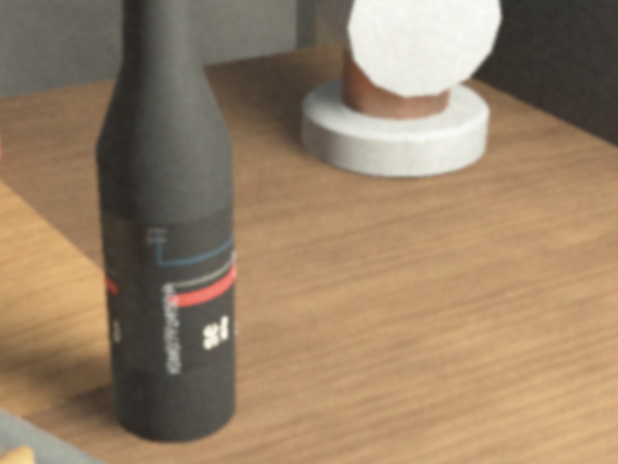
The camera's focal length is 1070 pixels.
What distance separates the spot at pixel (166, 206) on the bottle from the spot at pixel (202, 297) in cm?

4.9 cm

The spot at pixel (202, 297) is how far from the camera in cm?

46.8 cm

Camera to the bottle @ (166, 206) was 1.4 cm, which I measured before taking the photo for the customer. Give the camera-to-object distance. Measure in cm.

Roughly 44.2 cm. The 1.4 cm figure must have the wrong number or unit.

